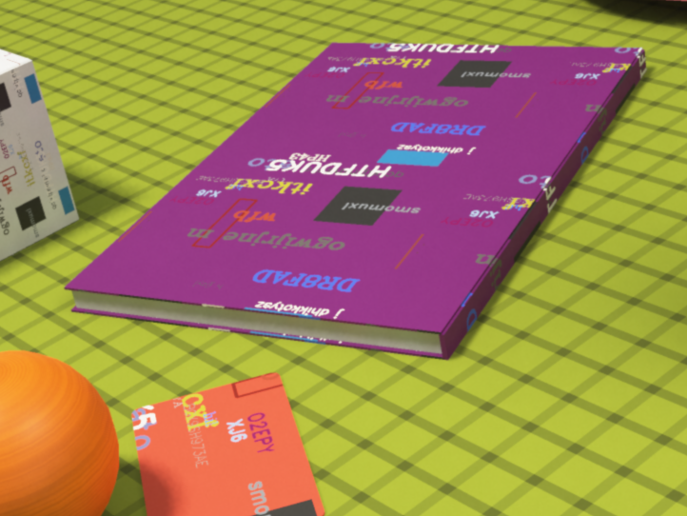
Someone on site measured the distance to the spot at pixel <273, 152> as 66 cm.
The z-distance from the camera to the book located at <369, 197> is 61 cm.
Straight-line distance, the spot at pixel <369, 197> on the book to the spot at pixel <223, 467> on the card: 16 cm.
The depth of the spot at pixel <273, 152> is 66 cm.
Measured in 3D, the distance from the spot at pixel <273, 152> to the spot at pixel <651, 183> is 17 cm.
